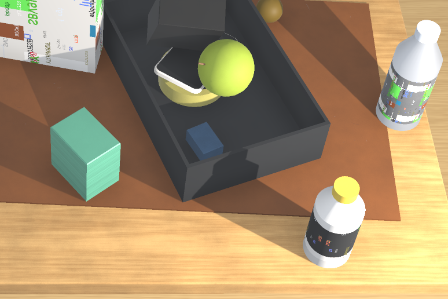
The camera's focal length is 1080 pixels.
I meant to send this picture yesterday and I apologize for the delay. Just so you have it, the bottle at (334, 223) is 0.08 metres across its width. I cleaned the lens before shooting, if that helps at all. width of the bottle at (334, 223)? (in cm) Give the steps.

Actual size = 8.0 cm, as given
No estimate is needed, so the answer is 8.0 cm.
